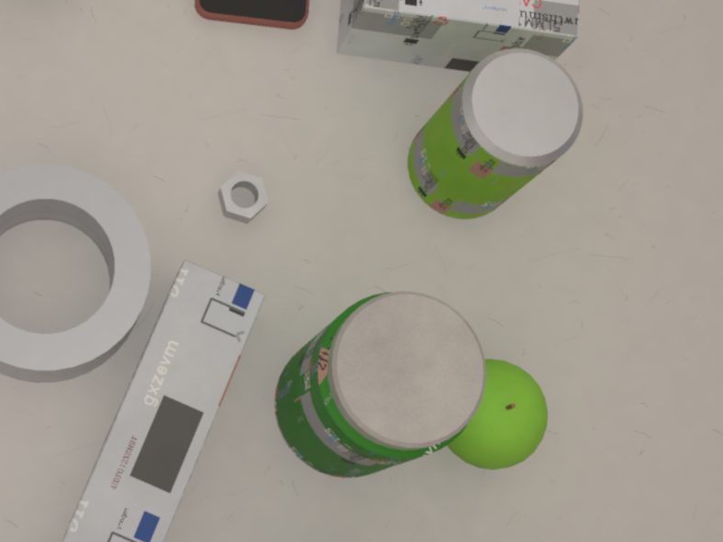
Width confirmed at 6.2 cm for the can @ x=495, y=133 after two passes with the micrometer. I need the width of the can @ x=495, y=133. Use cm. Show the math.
Physical size = 6.2 cm (your figure)
There's nothing to calculate: the width is 6.2 cm.
